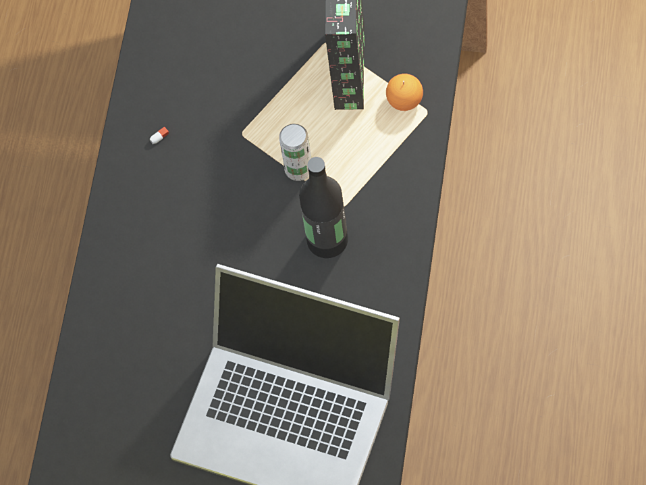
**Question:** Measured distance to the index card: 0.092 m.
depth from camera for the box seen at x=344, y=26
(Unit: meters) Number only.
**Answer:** 3.93

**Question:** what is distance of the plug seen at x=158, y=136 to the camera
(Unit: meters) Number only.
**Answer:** 4.16

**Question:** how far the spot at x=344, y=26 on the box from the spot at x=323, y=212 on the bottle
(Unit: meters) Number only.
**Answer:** 0.34

